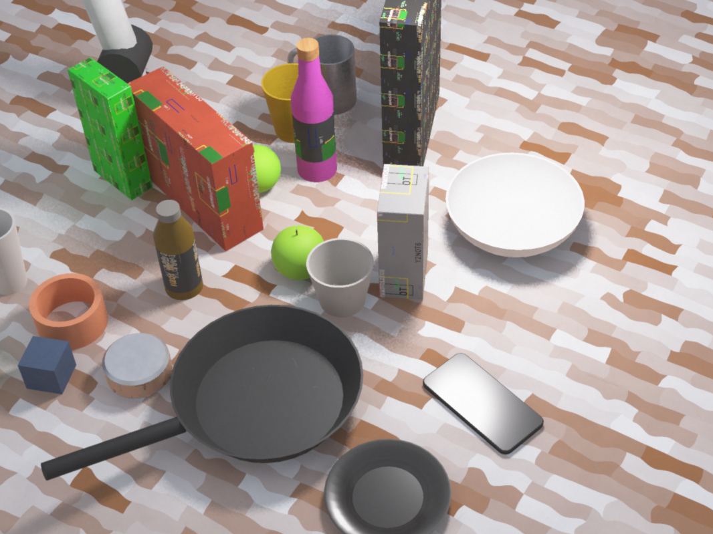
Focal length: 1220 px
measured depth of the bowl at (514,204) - 1.8 m
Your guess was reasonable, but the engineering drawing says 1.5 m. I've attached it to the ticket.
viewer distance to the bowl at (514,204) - 1.5 m
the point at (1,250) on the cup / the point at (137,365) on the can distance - 0.2 m
